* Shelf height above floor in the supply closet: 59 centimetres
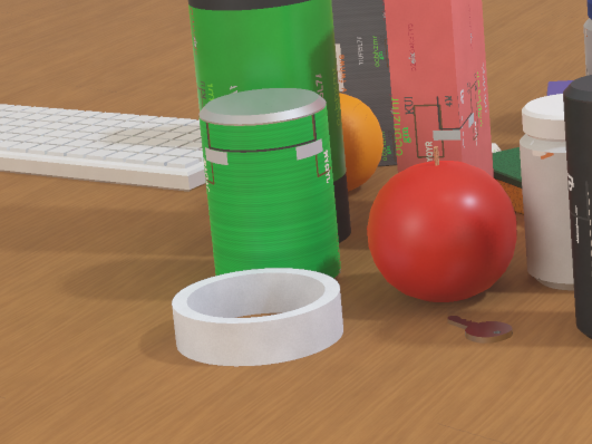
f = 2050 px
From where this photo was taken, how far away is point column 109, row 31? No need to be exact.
204 centimetres.
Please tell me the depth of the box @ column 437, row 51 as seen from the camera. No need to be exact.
121 centimetres.
